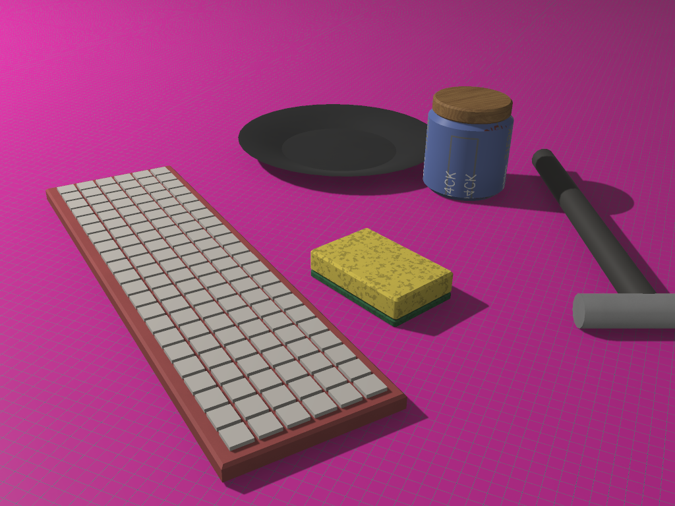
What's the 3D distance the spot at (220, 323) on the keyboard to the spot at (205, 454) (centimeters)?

roughly 11.9 centimeters

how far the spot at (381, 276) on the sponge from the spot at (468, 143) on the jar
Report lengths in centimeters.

The distance is about 21.6 centimeters.

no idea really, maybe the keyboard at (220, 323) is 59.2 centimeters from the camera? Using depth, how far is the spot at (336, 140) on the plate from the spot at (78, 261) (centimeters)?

They're about 37 centimeters apart.

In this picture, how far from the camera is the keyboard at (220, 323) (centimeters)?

Close to 55.4 centimeters.

